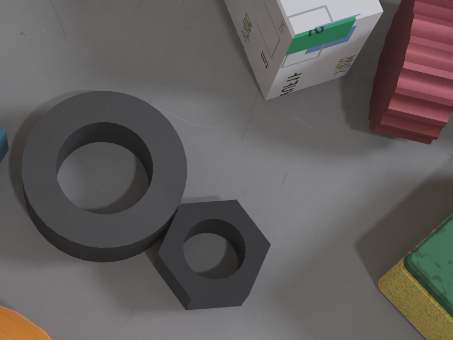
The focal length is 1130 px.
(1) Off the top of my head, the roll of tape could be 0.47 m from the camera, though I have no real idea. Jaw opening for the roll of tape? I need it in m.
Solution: ~0.054 m
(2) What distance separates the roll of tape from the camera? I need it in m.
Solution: ~0.379 m
